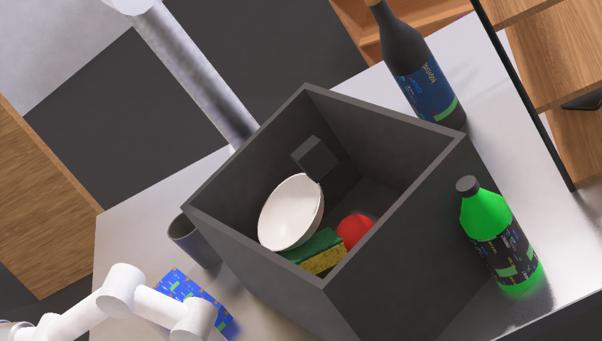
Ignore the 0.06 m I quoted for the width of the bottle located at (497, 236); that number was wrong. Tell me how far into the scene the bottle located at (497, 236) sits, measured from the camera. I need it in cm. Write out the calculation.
Real size ≈ 6.7 cm
Edge pixels: (474, 245), (516, 219)
Size in the image = √((516 − 474)² + (245 − 219)²) = 49 px
Focal length ≈ 1090 px
Depth = focal length × real size / size in the image = 1090 × 6.7 / 49 = 149.0 cm
